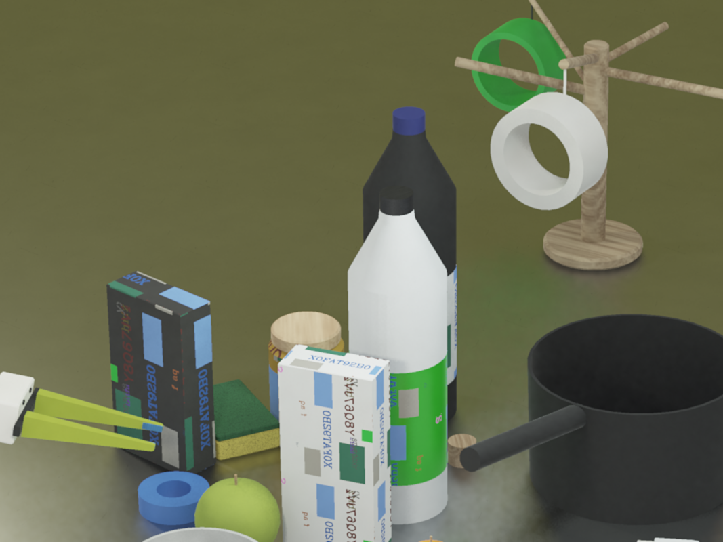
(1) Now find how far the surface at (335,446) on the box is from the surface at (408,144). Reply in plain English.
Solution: Looks like 1 foot.
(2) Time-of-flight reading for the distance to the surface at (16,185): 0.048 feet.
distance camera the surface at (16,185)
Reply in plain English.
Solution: 0.048 feet can't be right. It looks like about 12 feet.
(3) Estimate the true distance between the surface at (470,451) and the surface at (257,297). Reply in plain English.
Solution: Around 2.1 feet.
